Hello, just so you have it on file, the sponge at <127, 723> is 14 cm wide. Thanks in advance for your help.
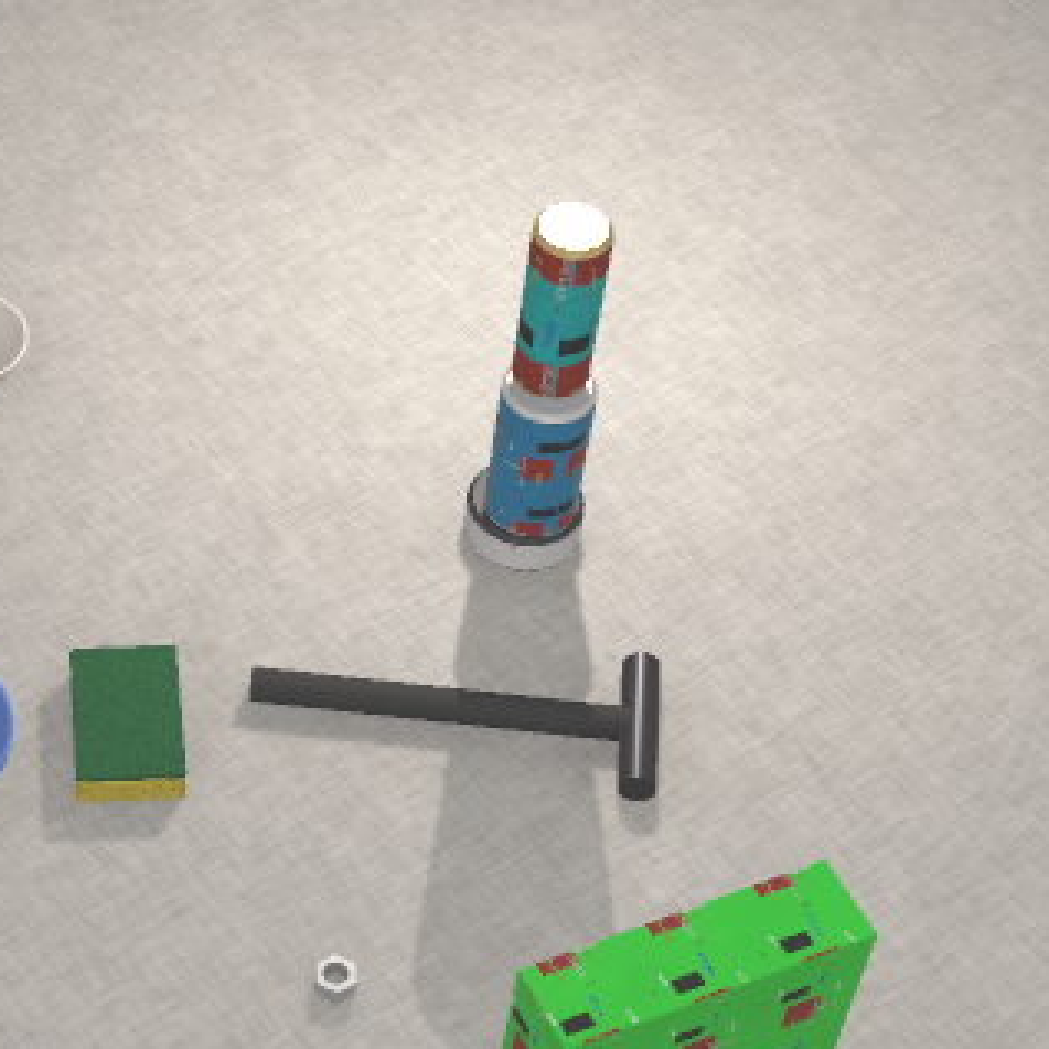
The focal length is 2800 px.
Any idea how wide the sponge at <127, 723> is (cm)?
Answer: 14 cm
